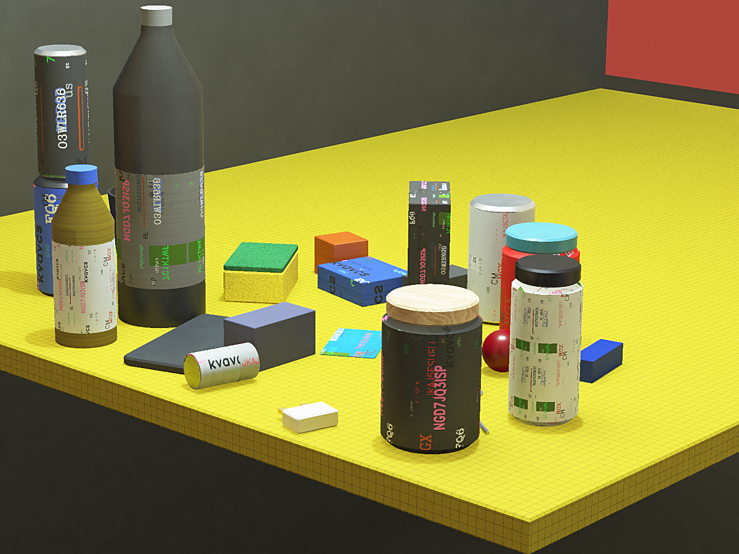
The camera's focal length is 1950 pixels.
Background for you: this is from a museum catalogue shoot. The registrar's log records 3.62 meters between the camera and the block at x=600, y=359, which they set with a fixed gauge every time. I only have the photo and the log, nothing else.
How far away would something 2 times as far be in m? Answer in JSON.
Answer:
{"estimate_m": 7.24}
